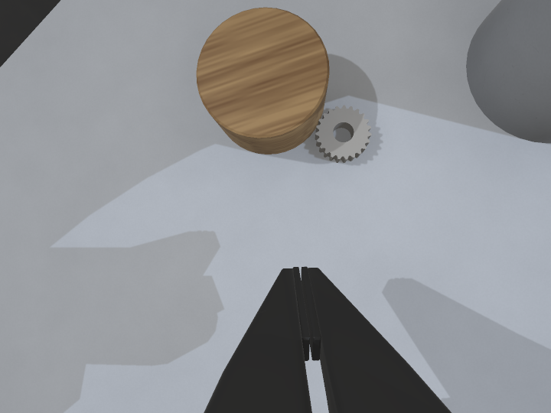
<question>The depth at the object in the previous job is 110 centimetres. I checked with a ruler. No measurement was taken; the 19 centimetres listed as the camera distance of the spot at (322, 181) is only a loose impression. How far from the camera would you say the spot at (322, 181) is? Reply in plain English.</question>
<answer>Maybe 16.6 centimetres.</answer>
